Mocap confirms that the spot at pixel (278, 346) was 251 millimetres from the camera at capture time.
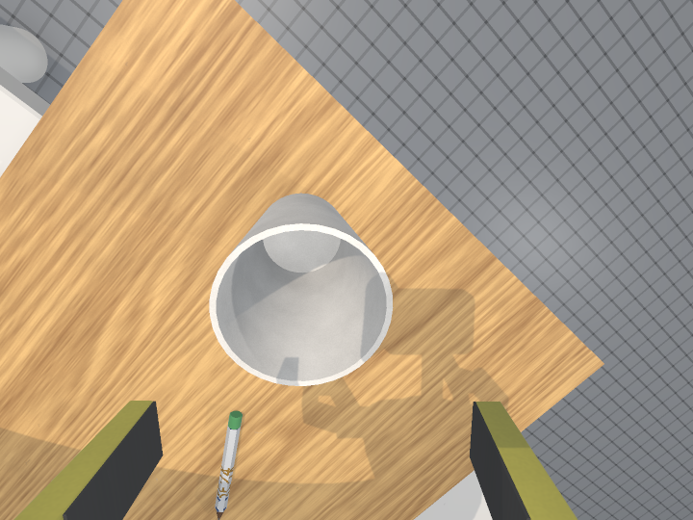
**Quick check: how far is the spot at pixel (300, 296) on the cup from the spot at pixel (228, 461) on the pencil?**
184 millimetres

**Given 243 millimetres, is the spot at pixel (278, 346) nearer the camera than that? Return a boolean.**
false

